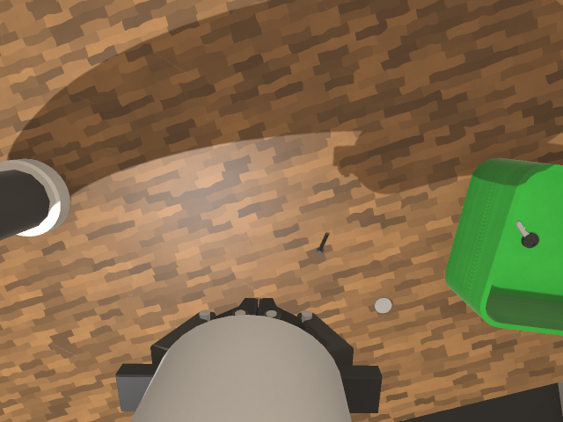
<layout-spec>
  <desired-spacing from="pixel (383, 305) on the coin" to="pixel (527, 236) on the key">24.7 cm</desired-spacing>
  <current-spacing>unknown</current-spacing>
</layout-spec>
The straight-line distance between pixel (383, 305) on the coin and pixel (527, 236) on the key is 18.9 cm.
